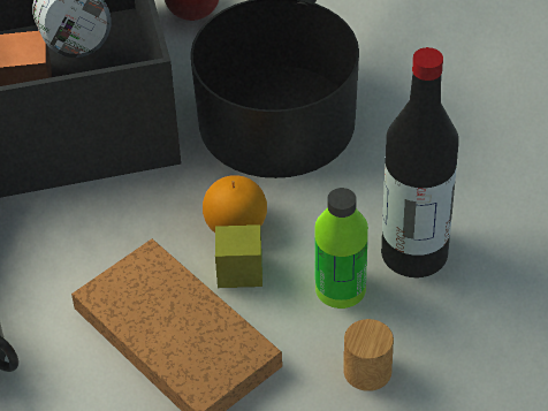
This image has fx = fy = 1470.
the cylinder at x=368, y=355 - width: 0.05 metres
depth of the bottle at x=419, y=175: 1.53 metres
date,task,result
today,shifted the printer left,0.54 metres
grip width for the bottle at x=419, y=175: 0.07 metres
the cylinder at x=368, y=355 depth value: 1.51 metres
